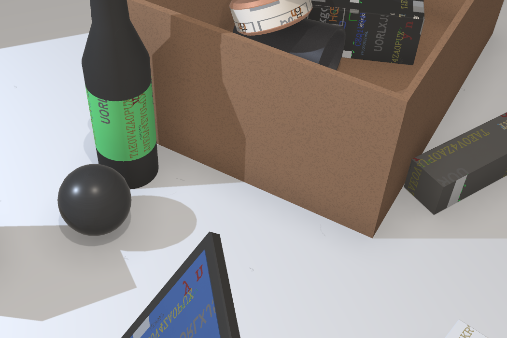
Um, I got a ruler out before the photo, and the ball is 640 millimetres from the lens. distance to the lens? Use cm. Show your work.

Depth ≈ 64.0 cm (from the question)
There's nothing to calculate: the depth is 64.0 cm.
